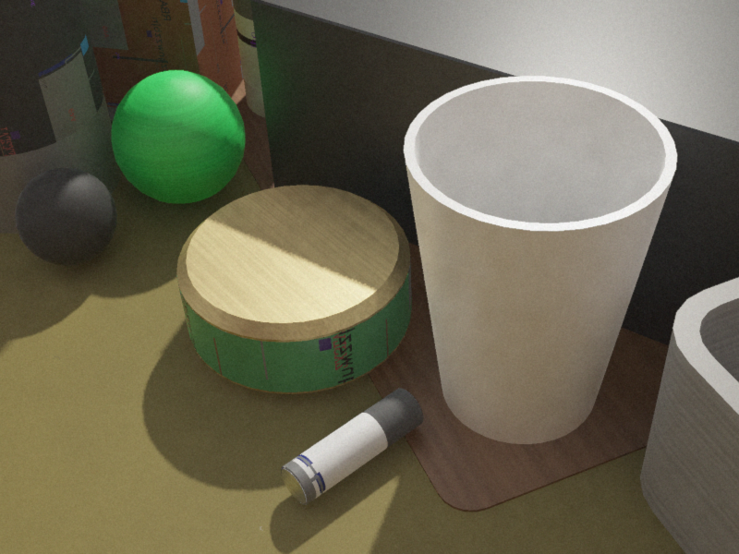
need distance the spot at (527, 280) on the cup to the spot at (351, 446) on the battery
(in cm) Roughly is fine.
Around 9 cm.
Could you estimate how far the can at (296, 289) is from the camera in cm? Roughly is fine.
35 cm or so.
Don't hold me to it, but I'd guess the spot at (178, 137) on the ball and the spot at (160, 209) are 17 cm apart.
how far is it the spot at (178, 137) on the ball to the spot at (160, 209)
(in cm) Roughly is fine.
It's about 5 cm.
